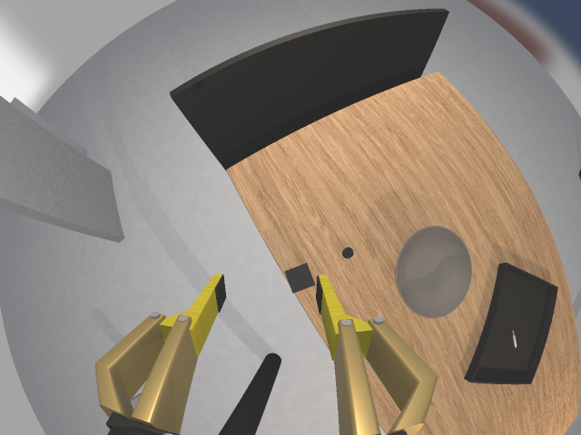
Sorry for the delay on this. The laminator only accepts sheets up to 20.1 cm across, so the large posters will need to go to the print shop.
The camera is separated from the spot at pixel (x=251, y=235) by 124.8 cm.
